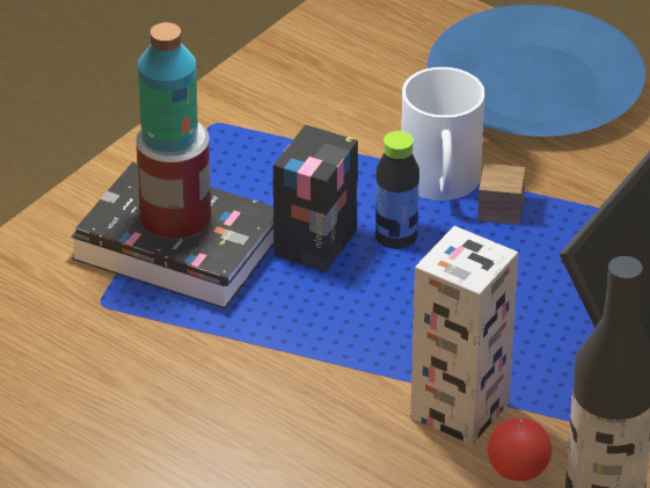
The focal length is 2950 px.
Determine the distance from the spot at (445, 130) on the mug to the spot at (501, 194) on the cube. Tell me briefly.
approx 9 cm
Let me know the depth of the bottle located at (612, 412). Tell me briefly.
Estimated at 267 cm.
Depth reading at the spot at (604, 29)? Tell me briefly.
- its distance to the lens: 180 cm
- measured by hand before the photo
180 cm.
